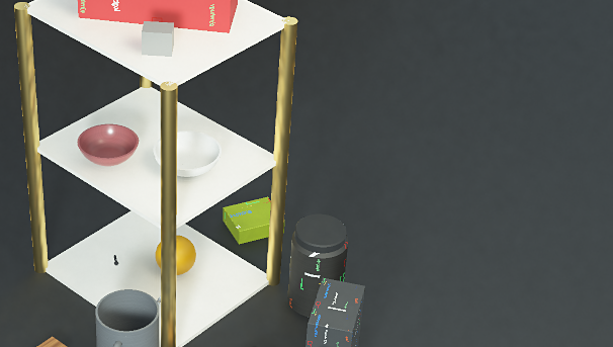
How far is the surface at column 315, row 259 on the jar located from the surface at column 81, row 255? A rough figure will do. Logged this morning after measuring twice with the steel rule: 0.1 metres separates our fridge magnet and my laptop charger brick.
~0.4 metres
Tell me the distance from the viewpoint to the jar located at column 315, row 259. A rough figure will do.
~1.9 metres
